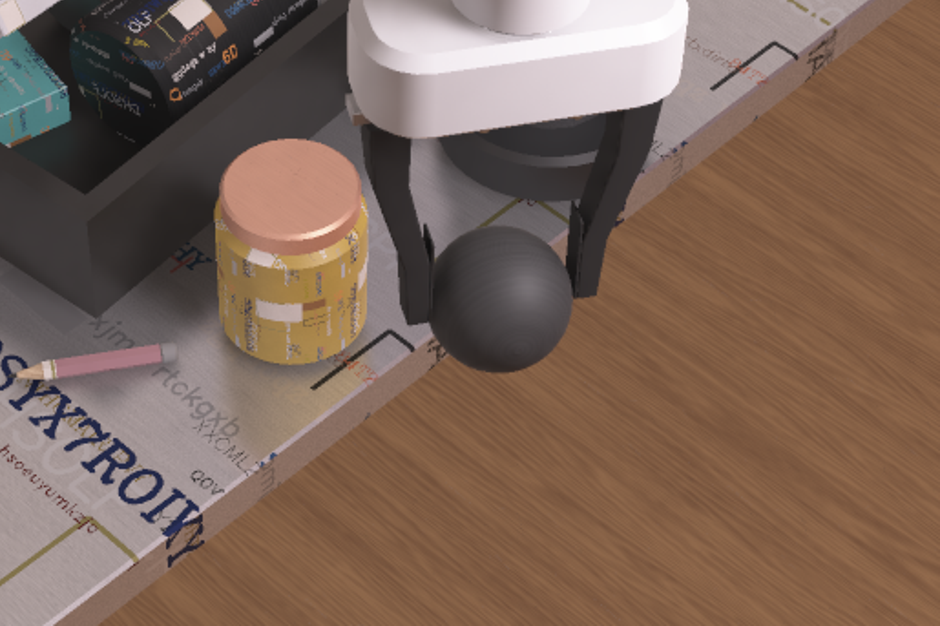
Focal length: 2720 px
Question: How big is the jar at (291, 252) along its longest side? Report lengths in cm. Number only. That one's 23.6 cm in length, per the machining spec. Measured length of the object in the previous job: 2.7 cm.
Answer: 23.6

